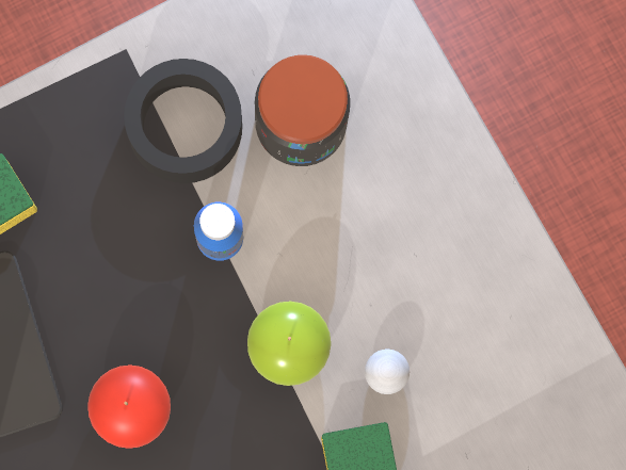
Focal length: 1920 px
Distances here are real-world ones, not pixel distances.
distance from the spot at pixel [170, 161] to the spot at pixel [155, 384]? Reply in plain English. About 0.2 metres, straight-line.
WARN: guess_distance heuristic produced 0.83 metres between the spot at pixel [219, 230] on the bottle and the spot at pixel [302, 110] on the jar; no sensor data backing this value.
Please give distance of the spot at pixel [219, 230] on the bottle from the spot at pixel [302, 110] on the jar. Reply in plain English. Roughly 0.13 metres in a straight line.
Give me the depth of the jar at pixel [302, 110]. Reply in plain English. 1.65 metres, roughly.
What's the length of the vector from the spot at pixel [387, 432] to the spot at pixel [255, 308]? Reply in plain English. 0.16 metres or so.
